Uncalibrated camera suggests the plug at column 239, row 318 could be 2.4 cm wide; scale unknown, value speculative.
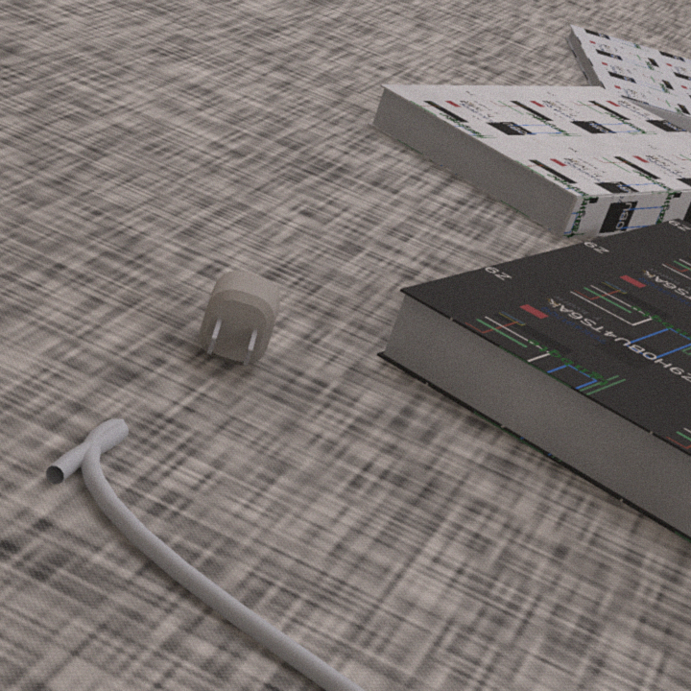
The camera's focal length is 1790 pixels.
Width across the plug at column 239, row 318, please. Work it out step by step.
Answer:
Depth: about 61.3 cm
Endpoints: (207, 307), (273, 329)
Apparent span = sqrt((273 - 207)^2 + (329 - 307)^2) = 70 px
True span = depth * apparent span / focal length = 61.3 * 70 / 1790 = 2.4 cm
